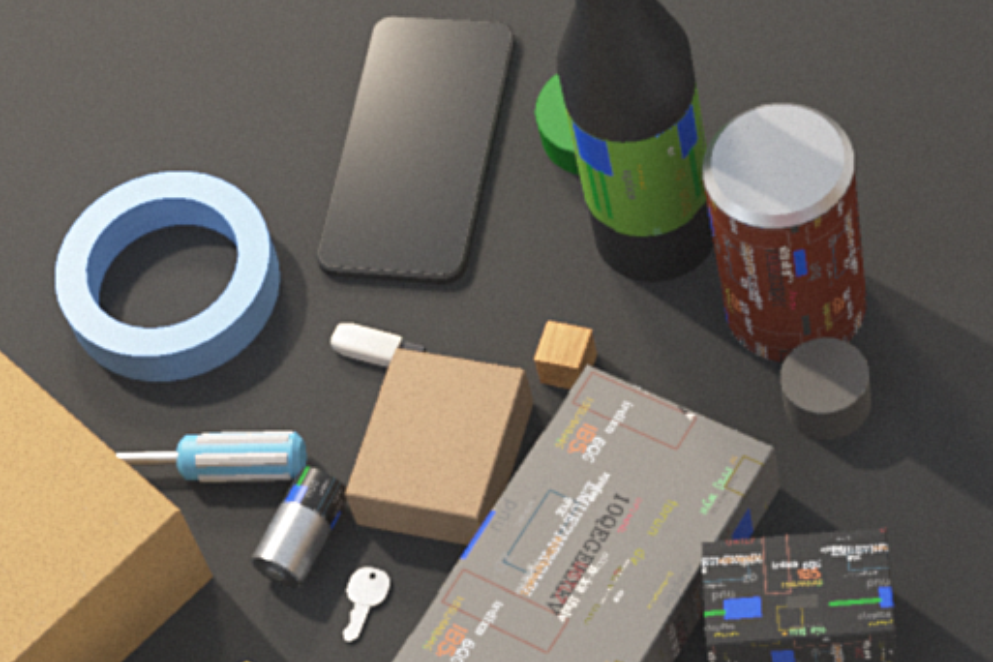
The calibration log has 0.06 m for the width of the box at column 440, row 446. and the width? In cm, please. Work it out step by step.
Physical size ≈ 6.0 cm (given)
Answer: 6.0 cm
